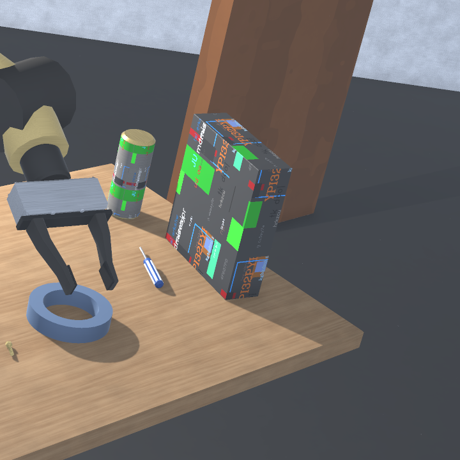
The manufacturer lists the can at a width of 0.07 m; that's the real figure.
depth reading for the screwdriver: 2.84 m
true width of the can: 0.07 m
